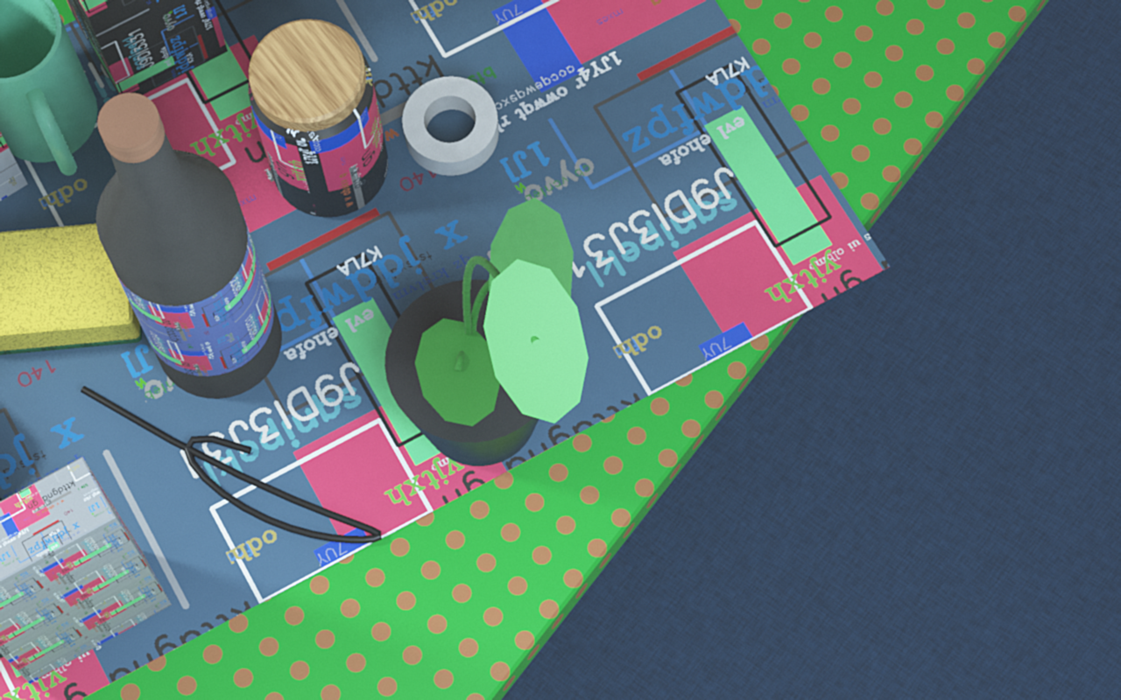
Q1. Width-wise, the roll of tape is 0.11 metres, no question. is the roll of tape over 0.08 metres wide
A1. yes

